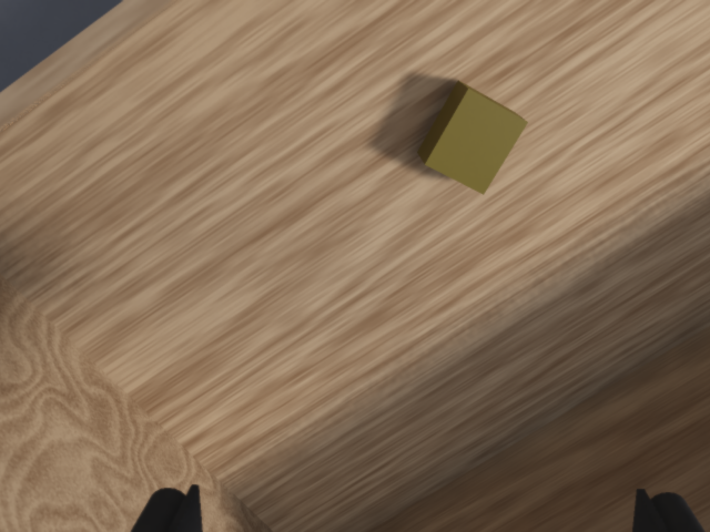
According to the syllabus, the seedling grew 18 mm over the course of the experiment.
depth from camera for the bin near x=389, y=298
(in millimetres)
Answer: The bin near x=389, y=298 sits about 223 mm away.
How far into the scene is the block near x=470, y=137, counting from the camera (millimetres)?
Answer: Around 191 mm.
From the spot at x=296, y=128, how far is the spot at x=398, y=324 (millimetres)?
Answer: roughly 70 mm
